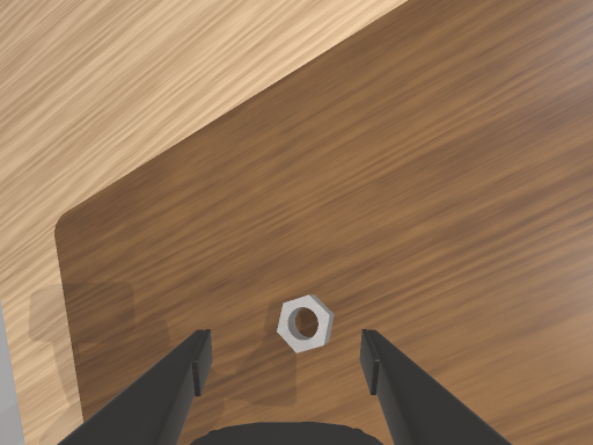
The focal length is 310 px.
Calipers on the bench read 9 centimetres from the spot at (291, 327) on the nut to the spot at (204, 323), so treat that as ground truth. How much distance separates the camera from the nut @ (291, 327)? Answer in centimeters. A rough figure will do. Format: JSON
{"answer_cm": 25}
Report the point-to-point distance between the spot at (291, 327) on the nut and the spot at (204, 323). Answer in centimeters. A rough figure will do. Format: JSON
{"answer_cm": 9}
